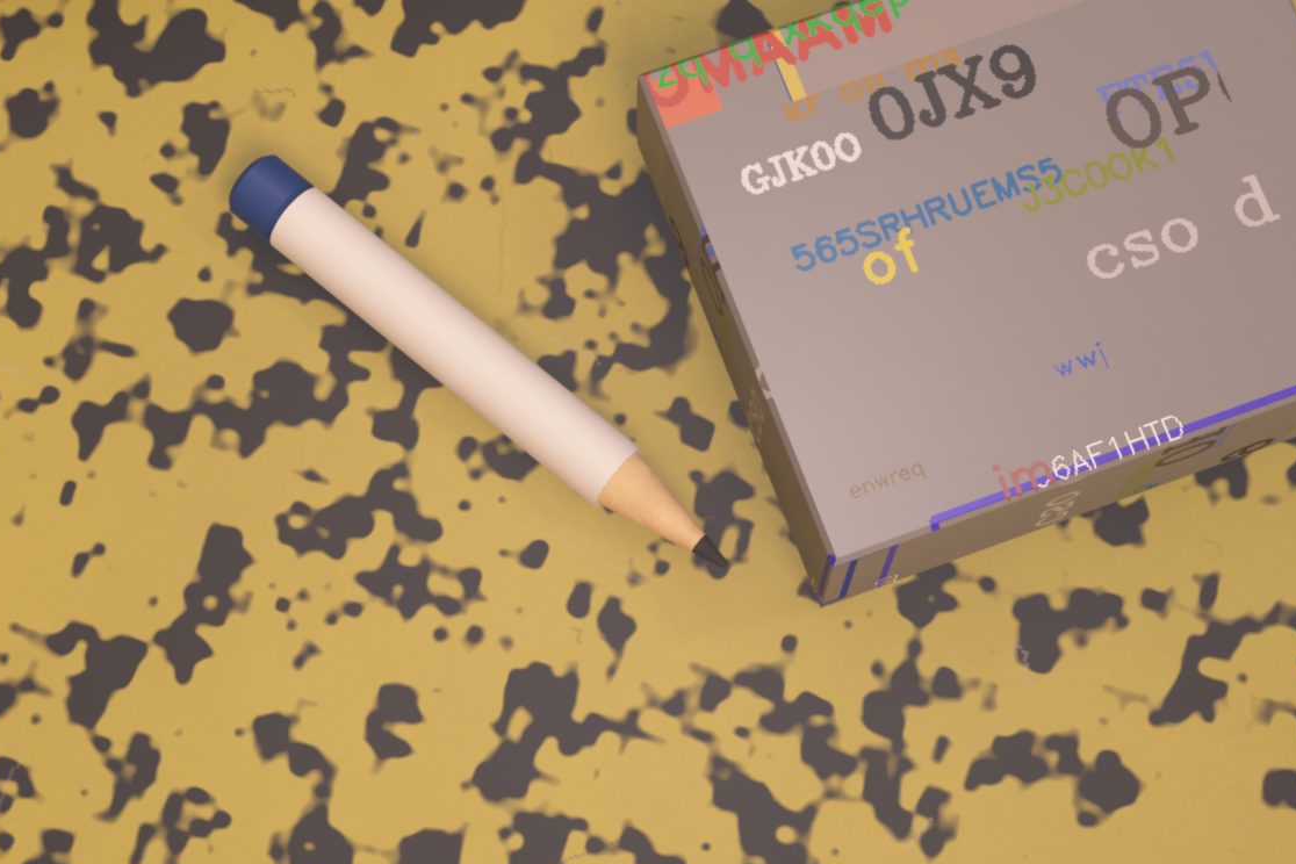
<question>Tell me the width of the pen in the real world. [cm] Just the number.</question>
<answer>1</answer>
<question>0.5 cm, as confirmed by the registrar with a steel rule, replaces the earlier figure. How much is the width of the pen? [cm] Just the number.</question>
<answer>0.5</answer>
